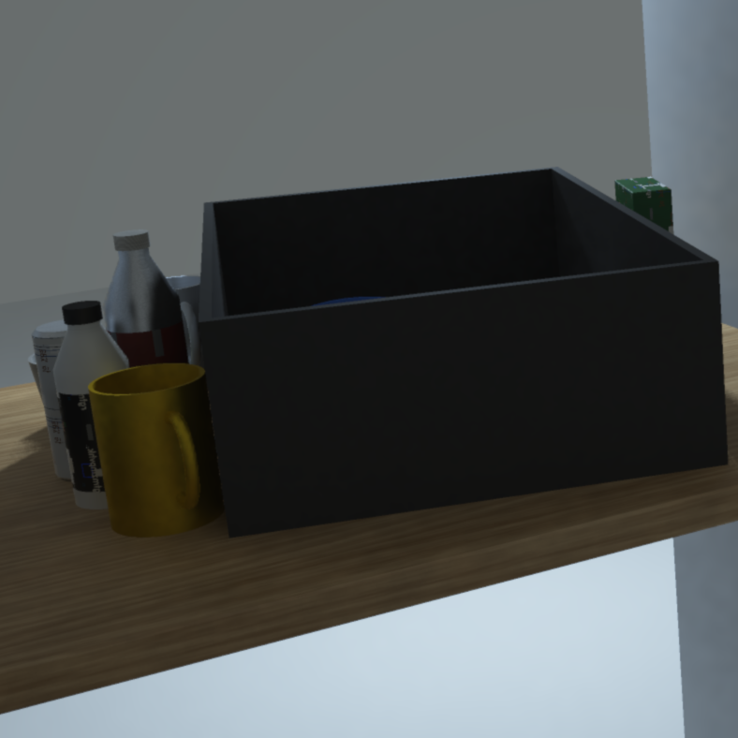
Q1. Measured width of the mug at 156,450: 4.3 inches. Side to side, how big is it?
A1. 4.3 inches

